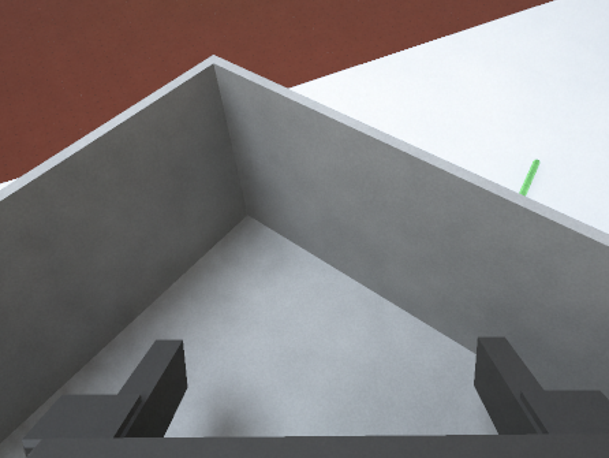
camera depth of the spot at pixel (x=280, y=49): 1587 millimeters.
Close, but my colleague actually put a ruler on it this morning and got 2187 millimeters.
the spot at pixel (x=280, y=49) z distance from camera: 2187 millimeters.
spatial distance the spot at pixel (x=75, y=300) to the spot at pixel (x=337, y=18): 2425 millimeters.
